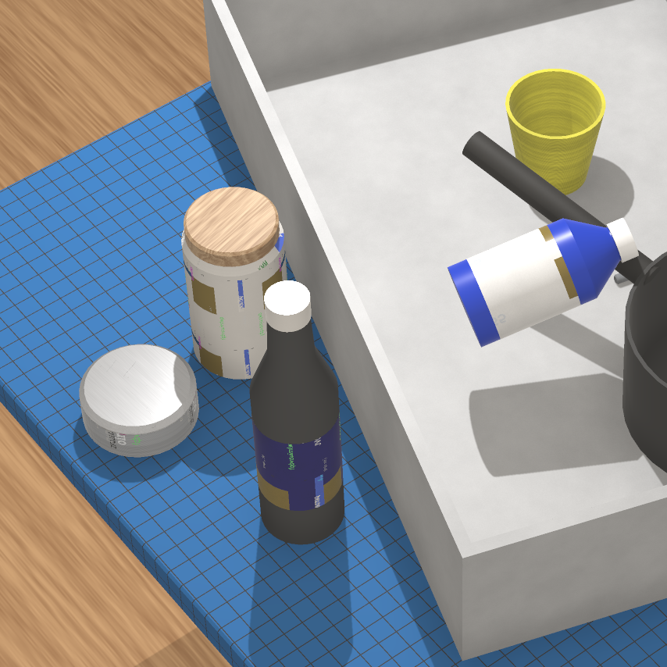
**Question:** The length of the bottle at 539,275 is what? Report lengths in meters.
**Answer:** 0.13 metres

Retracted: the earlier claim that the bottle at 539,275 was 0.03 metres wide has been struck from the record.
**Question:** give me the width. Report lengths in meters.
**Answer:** 0.06 metres

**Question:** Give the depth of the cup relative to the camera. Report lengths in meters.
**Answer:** 2.14 metres

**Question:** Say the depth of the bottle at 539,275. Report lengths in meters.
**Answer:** 1.91 metres

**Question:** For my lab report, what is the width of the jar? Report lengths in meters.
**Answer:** 0.07 metres

